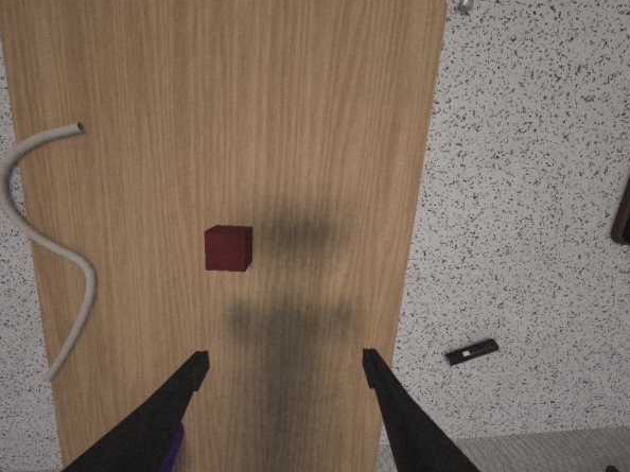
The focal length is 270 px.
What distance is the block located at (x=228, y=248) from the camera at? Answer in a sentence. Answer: The depth at the block located at (x=228, y=248) is 192 mm.
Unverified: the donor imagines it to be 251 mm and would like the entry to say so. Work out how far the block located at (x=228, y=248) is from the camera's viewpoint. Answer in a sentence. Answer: Relative to the camera, the block located at (x=228, y=248) sits at a depth of 192 mm.
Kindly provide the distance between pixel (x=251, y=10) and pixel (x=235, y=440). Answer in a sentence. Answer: Taking depth into account, pixel (x=251, y=10) and pixel (x=235, y=440) are 372 mm apart.
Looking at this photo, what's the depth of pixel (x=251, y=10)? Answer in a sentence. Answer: The distance between the lens and pixel (x=251, y=10) is 187 mm.
